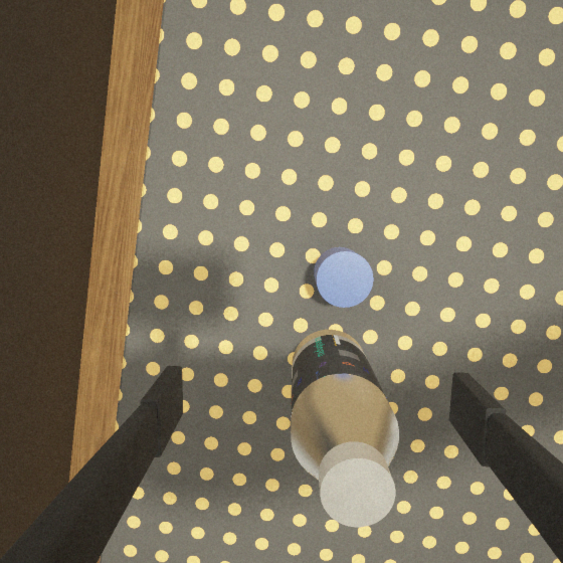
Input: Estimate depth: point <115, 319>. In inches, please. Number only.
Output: 43.5
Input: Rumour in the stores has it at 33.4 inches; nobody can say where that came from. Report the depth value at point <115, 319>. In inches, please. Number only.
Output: 43.5
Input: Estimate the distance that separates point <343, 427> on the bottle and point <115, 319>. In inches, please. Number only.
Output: 39.6
